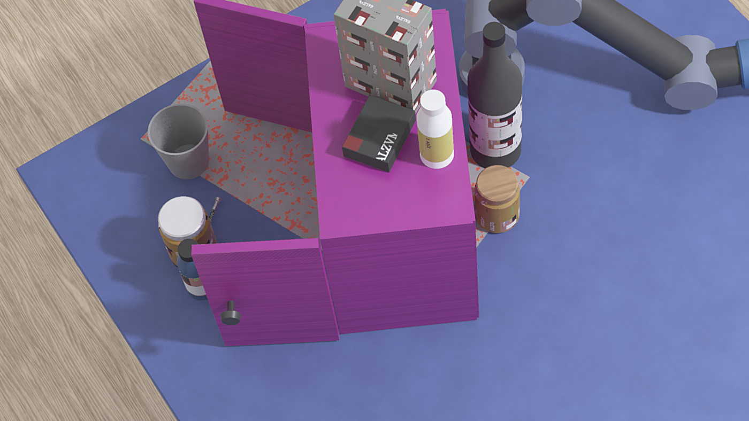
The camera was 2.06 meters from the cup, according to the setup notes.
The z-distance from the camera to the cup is 2.06 meters.
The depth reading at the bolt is 2.02 meters.
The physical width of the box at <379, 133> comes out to 0.06 meters.
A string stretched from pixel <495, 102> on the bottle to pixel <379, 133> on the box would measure 0.2 meters.
